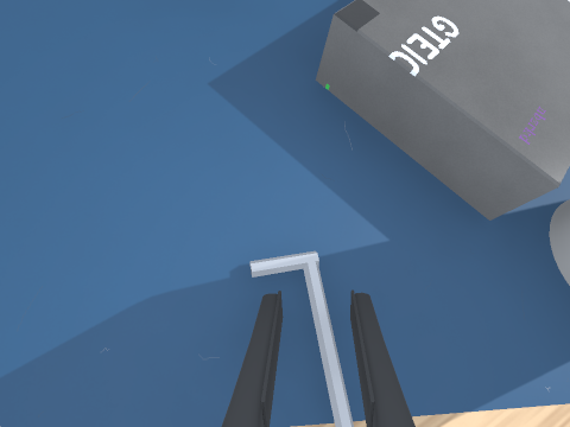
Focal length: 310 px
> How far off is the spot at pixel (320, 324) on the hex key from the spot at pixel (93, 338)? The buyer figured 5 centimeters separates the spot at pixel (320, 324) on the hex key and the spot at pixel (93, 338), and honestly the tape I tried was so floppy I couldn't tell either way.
I'd say 6.9 centimeters.
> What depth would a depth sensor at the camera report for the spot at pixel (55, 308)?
10 centimeters from the camera.
